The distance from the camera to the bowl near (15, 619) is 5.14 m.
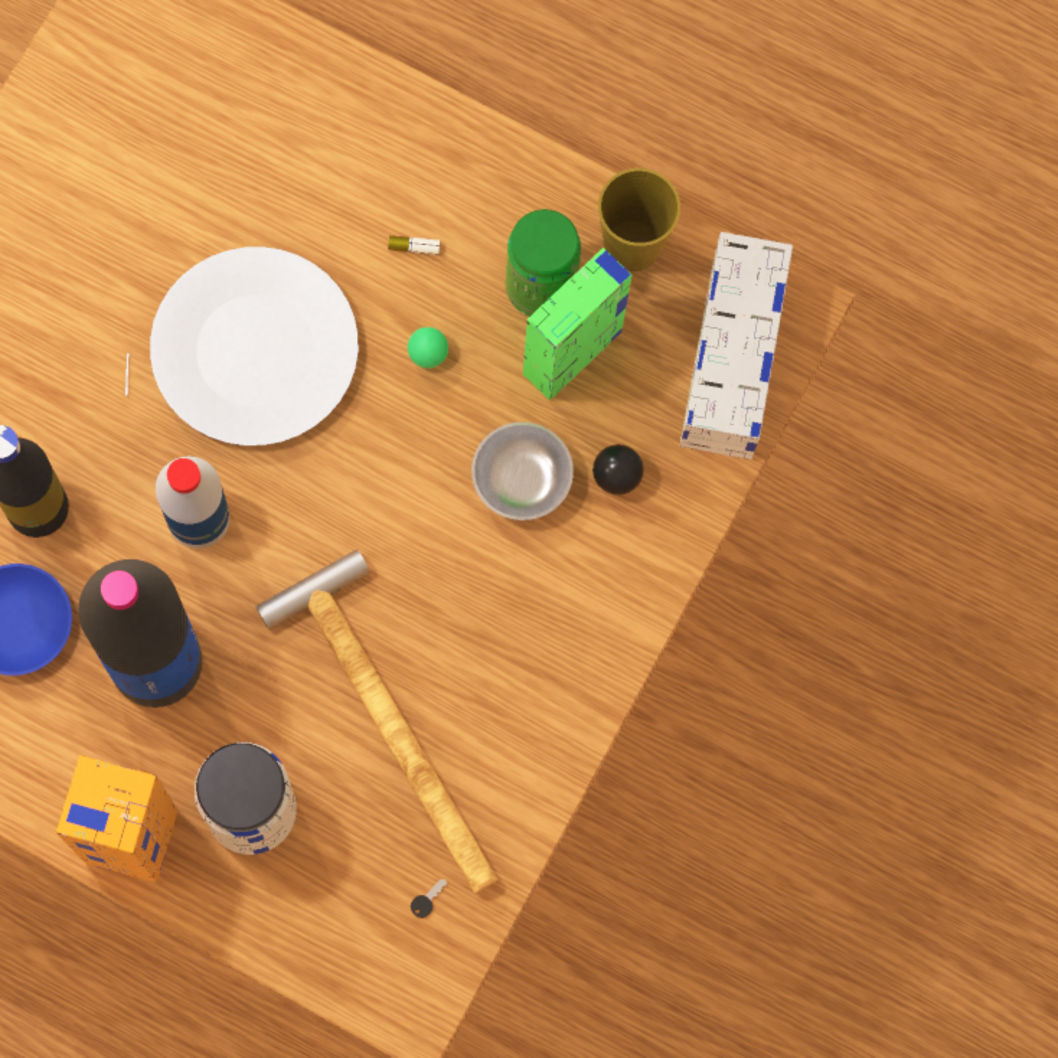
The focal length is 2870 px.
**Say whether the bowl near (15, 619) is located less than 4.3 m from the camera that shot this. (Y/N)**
N.

